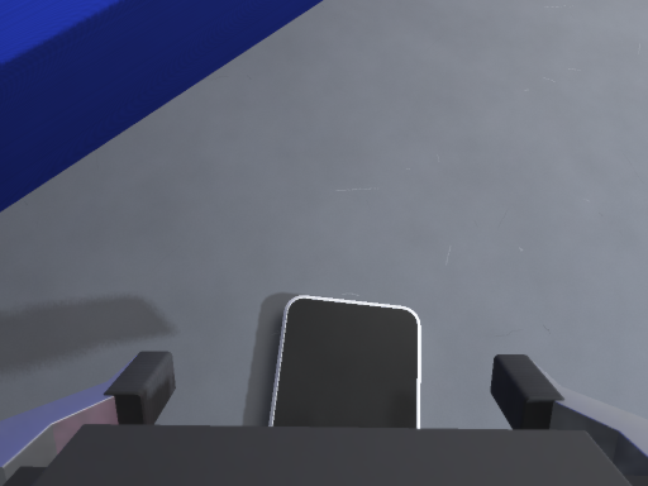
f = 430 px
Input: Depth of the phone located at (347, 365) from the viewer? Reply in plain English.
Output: 20.5 cm, roughly.
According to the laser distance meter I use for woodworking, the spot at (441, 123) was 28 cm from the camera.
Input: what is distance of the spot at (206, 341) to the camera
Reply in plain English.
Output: The depth is 21.6 cm.
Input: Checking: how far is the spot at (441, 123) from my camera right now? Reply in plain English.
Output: I'll go with the given 28 cm.
